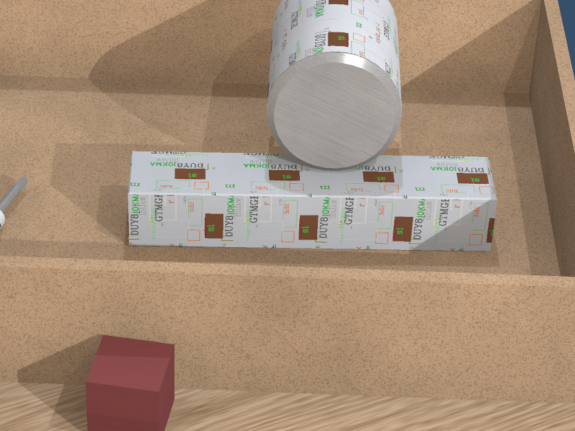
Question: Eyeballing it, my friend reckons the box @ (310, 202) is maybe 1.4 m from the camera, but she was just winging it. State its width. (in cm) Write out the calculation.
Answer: Depth ≈ 103.6 cm
Edges: (311, 247), (313, 168)
Size in pixels = √((313 - 311)² + (247 - 168)²) = 79 px
Focal length ≈ 1850 px
Real size = depth × size in pixels / focal length = 103.6 × 79 / 1850 = 4.4 cm
